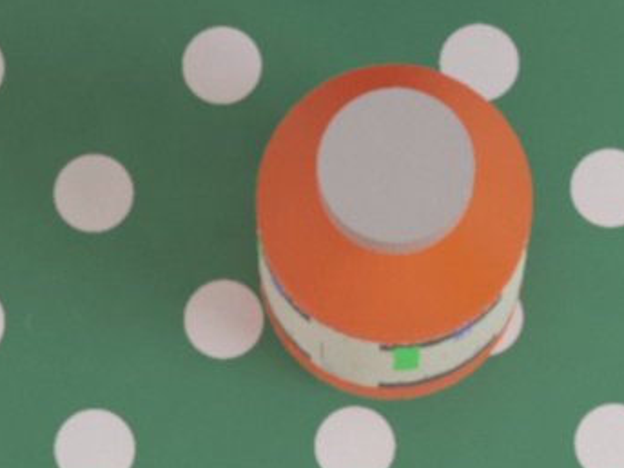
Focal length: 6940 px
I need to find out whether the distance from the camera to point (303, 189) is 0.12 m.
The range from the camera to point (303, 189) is 1.34 m.
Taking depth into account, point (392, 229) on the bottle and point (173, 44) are 0.14 m apart.
